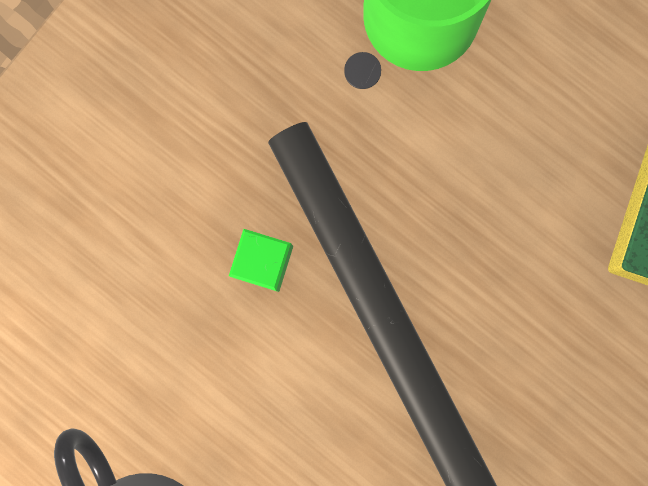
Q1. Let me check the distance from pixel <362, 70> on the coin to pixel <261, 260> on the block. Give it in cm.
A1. roughly 12.7 cm

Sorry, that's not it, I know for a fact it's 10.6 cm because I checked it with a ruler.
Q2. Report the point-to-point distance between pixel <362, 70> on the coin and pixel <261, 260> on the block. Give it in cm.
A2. The stated value is 10.6 cm.

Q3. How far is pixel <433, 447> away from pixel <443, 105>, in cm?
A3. Straight line: 16.2 cm.

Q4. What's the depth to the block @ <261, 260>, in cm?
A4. The depth is 47.6 cm.

